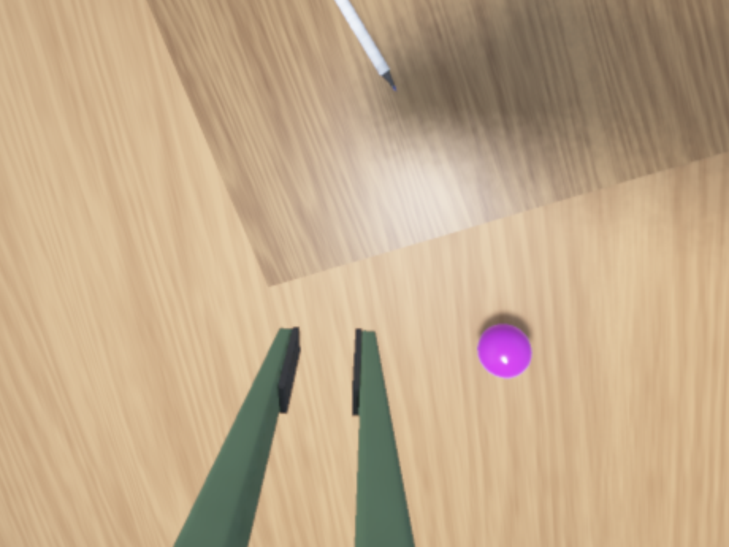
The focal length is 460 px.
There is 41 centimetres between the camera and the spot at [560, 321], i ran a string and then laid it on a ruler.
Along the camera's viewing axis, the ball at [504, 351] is 38 centimetres out.
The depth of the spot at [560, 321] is 41 centimetres.
